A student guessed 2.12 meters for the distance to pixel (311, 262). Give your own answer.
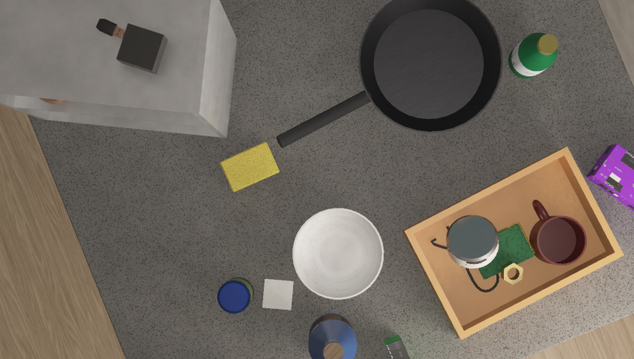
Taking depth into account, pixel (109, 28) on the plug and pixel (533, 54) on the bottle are 0.72 meters apart.
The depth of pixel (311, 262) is 2.35 meters.
